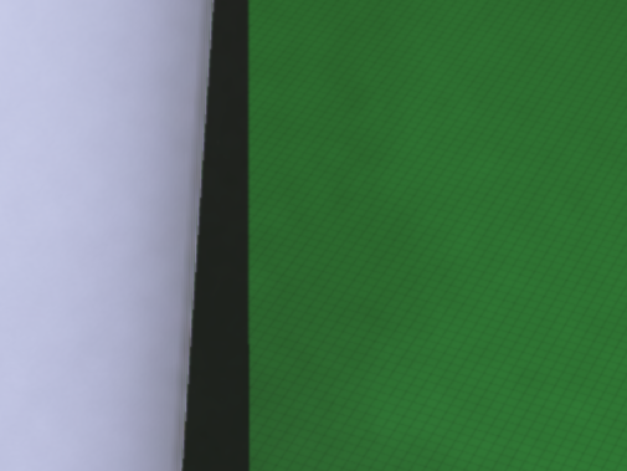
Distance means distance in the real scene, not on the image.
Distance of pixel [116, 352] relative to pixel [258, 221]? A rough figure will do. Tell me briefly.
About 91 inches, straight-line.
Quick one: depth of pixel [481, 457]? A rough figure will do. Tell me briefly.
It's roughly 94 inches from the lens.
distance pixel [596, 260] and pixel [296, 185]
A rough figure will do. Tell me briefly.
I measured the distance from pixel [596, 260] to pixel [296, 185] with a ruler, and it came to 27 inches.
Straight line: 27 inches.
